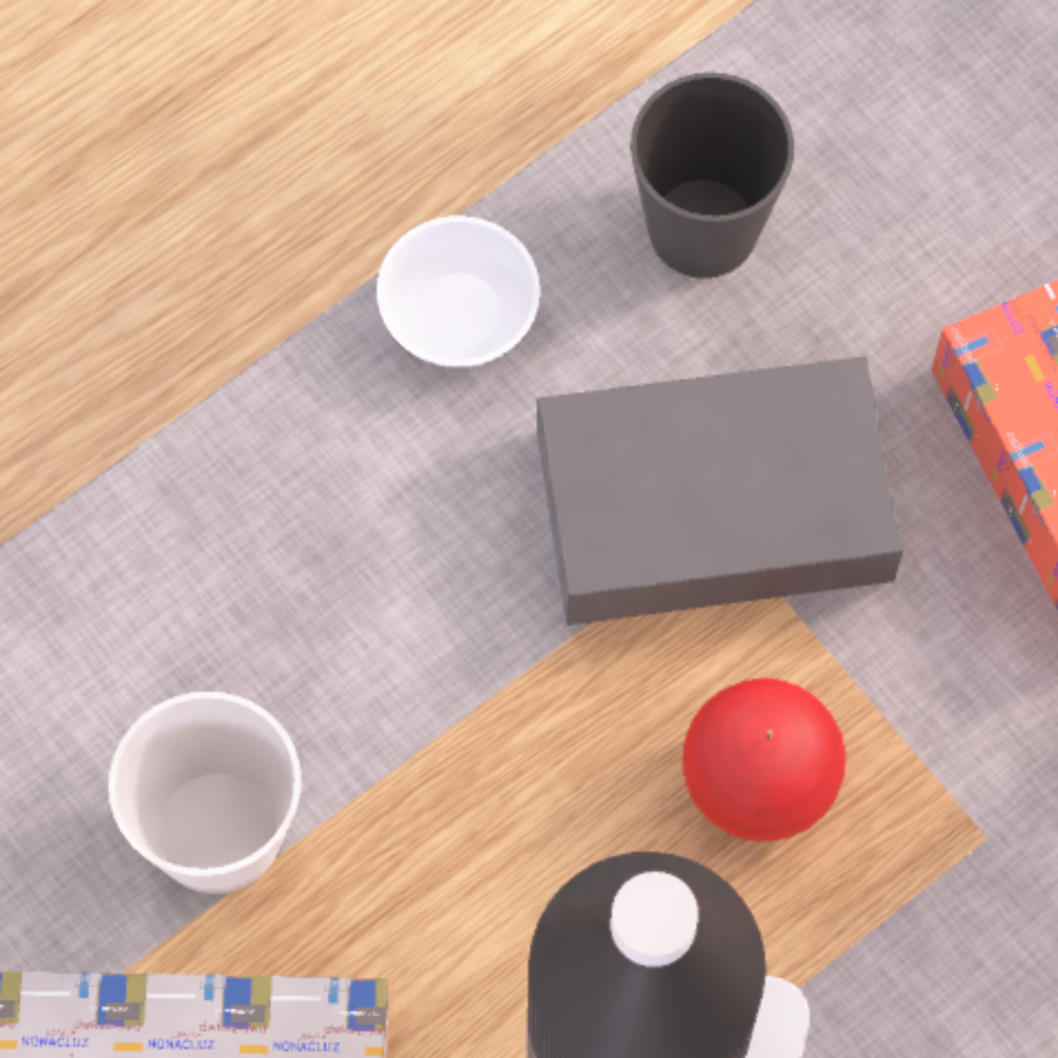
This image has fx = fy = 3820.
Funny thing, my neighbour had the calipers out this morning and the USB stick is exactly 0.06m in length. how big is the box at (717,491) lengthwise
0.17m end to end.
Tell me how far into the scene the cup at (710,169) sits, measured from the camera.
Somewhere near 2.03m.
